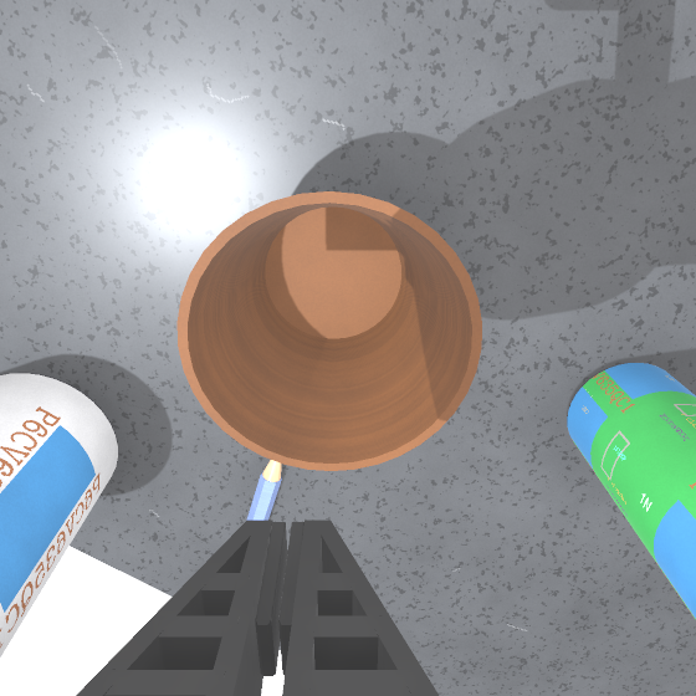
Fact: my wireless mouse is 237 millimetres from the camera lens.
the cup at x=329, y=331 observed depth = 237 millimetres
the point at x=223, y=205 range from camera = 218 millimetres
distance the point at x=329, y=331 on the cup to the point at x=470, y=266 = 67 millimetres
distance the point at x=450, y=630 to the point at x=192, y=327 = 264 millimetres
